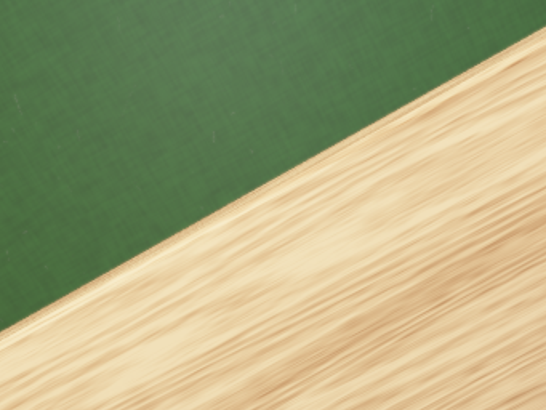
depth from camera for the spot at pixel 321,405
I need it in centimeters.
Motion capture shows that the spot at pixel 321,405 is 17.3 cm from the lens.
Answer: 17.3 cm
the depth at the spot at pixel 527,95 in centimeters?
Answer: 16.7 cm
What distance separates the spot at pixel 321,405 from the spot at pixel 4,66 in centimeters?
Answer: 97.7 cm
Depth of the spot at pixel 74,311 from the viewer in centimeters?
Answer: 16.5 cm
